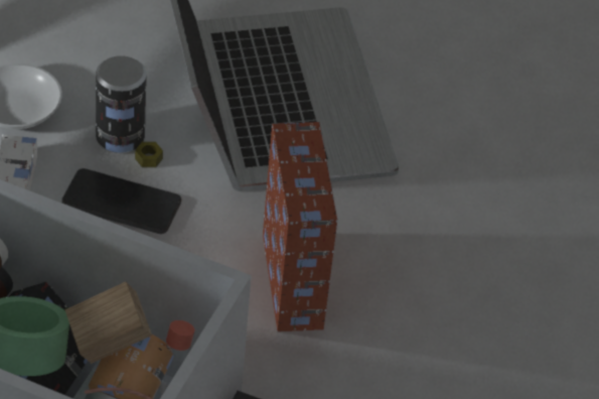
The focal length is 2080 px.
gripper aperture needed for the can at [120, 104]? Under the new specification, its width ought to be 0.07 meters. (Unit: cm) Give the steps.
Distance ≈ 271.5 cm
Opposite edges: (96, 104), (145, 104)
Span in pixels = 145 − 96 = 49 px
Physical span = distance × span in pixels ÷ focal length = 271.5 × 49 ÷ 2080 = 6.4 cm
